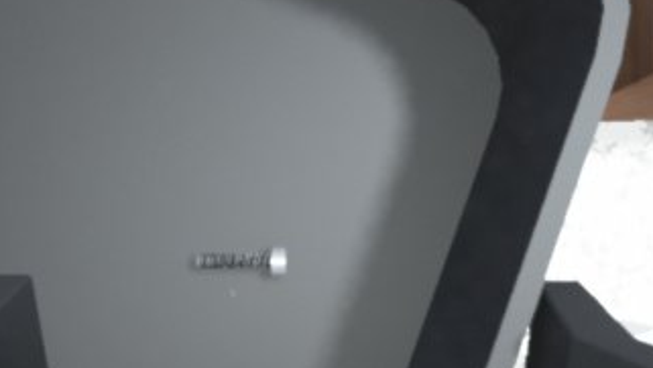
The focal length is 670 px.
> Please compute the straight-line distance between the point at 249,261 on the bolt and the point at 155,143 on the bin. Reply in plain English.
I'd say 3.9 centimetres.
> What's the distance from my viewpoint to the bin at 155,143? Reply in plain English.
It's 17.3 centimetres away.
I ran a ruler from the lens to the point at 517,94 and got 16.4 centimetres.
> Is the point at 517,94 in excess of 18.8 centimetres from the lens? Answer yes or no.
no
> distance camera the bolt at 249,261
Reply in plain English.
That's 16.6 centimetres.
